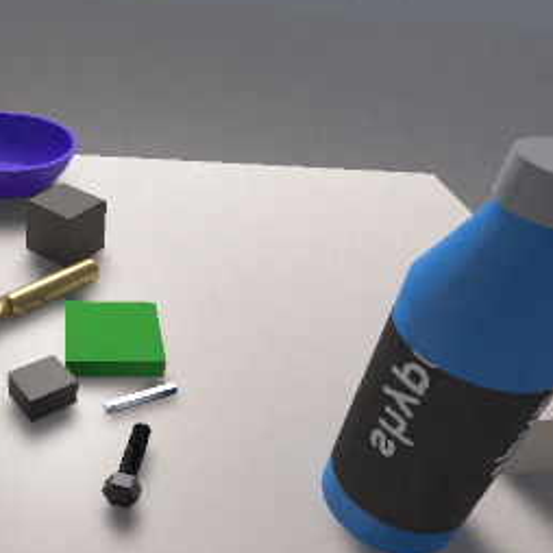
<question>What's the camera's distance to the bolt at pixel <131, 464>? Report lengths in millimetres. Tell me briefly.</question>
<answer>Around 228 millimetres.</answer>
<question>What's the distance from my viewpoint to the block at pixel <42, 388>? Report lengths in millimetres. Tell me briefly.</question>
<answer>Somewhere near 245 millimetres.</answer>
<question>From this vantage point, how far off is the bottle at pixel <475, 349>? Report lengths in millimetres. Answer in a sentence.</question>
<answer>I'd estimate 187 millimetres.</answer>
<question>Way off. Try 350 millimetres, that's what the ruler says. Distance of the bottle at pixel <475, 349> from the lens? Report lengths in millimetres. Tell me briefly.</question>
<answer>350 millimetres, as you mentioned.</answer>
